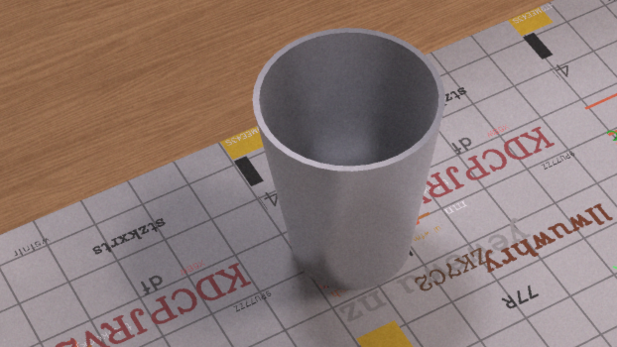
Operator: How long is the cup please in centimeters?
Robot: approximately 12.6 cm
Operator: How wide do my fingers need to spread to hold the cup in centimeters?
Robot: approximately 8.1 cm
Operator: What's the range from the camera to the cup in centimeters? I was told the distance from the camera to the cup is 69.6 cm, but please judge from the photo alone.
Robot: approximately 76 cm
